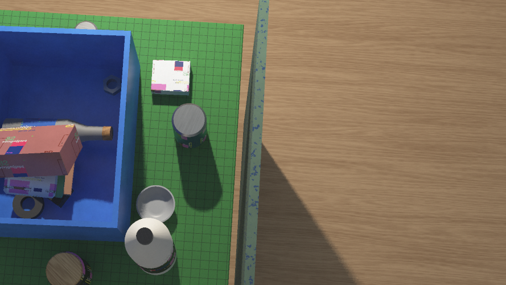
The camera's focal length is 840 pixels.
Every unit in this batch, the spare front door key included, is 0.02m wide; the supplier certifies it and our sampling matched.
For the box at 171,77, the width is 0.08m.
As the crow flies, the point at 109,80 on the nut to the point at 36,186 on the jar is 0.32m.
